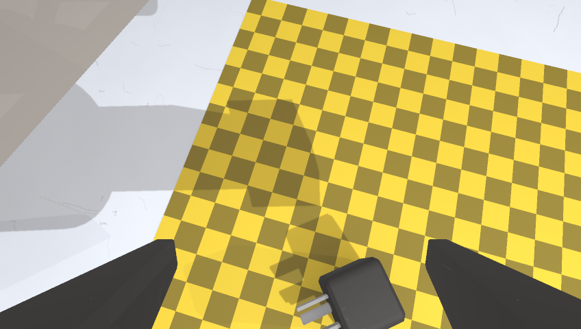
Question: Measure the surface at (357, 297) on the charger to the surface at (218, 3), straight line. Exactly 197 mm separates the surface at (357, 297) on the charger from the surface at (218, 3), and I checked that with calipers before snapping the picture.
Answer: 197 mm.

